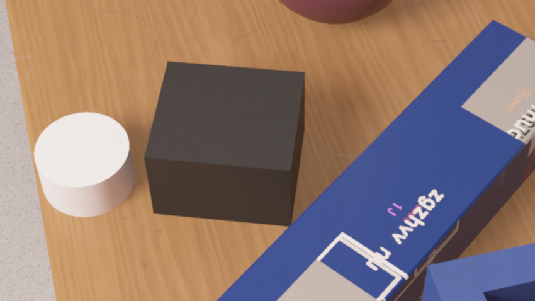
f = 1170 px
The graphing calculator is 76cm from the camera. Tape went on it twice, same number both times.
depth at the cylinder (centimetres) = 48
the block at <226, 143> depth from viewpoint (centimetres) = 46
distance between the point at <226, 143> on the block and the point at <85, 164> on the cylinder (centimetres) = 6
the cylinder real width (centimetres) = 4
